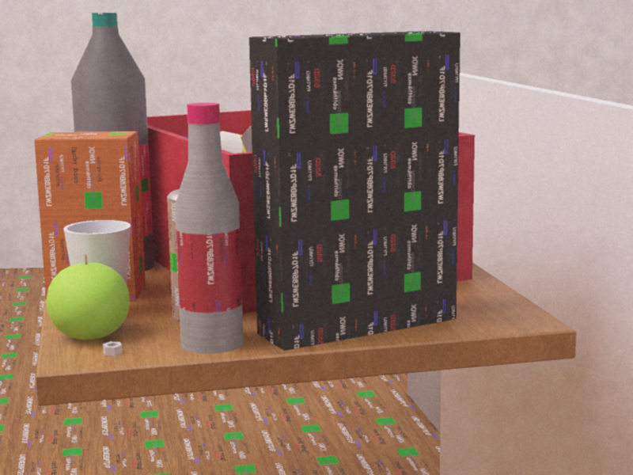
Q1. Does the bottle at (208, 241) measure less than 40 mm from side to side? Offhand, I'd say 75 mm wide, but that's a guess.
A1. no

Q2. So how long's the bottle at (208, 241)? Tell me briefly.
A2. Maybe 234 mm.

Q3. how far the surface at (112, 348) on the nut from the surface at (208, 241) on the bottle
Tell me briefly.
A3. Looks like 137 mm.

